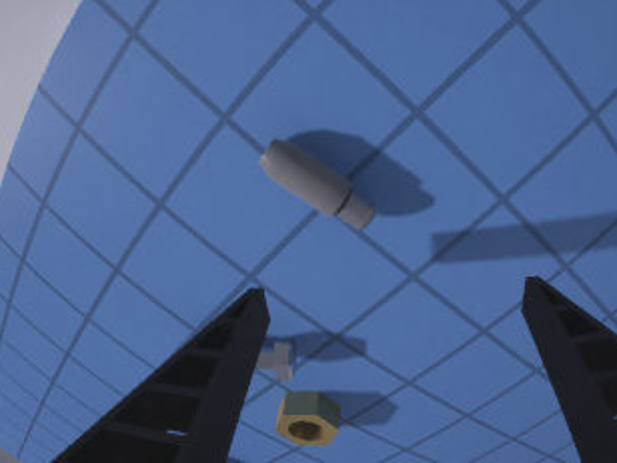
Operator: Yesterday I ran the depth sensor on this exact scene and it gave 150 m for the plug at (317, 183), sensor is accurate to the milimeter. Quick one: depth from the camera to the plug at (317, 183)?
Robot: I think there's been a mix-up: it looks like 149 mm, not 150 m.
